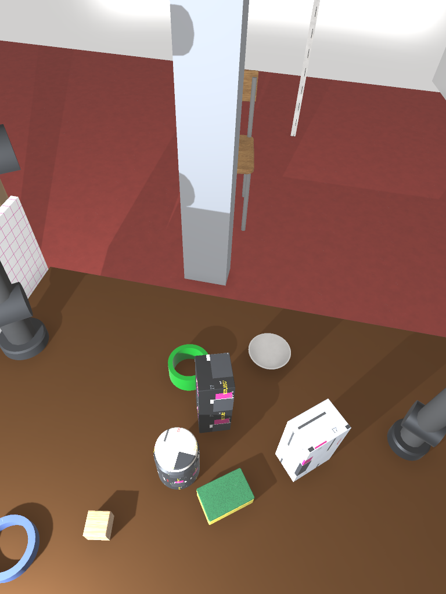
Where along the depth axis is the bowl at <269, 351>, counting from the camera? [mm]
The depth is 1004 mm.
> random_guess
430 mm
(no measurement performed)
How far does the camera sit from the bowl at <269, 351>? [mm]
Somewhere near 1004 mm.
